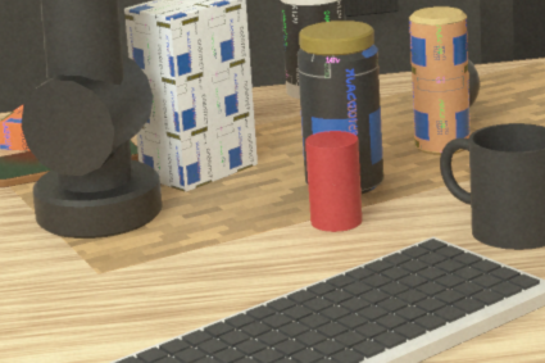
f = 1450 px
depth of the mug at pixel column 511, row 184 Around 1145 mm.
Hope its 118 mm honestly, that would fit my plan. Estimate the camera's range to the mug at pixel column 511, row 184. Around 1145 mm.
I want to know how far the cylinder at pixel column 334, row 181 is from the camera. Around 1210 mm.
